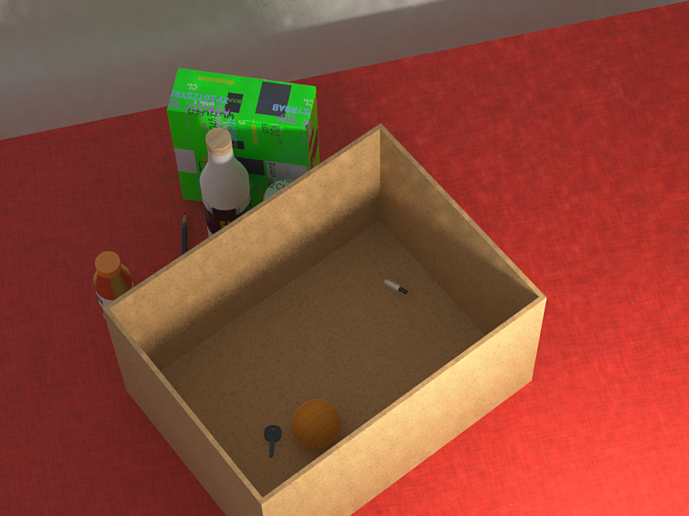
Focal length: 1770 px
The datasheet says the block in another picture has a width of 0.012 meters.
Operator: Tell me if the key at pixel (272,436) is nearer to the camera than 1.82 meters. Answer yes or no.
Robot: no
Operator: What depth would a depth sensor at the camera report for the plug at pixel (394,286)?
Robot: 2.24 meters
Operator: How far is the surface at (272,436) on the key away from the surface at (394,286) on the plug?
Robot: 0.25 meters
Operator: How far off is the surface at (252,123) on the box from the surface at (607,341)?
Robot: 0.52 meters
